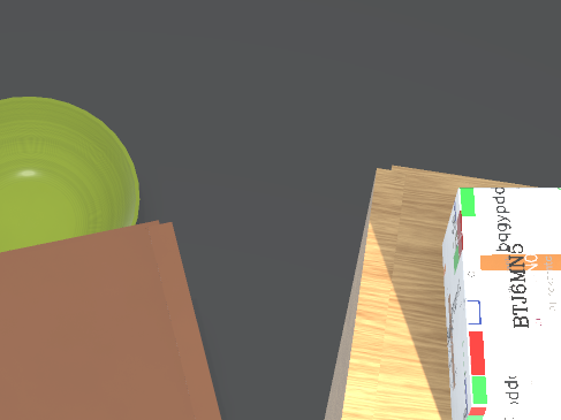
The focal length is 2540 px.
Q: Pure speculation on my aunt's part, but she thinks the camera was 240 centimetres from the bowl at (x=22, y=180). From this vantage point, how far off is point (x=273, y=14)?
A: 213 centimetres
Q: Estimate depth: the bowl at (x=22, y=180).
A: 205 centimetres
